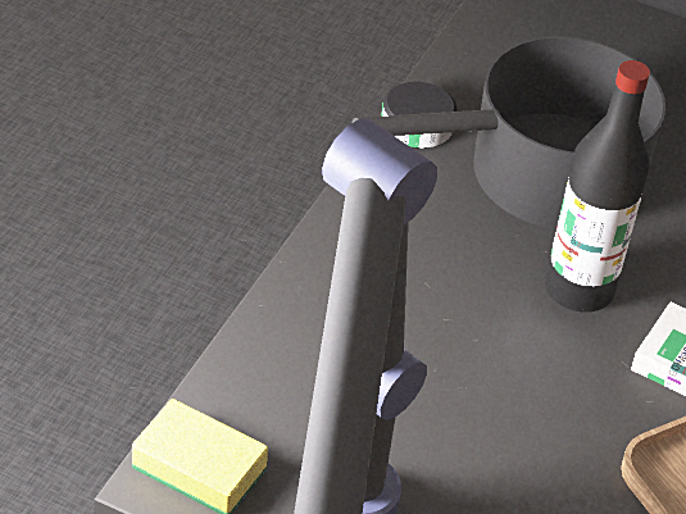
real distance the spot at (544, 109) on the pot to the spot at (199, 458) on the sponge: 0.68 m
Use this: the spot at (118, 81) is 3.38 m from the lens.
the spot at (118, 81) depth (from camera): 3.38 m
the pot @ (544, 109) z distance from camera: 2.26 m
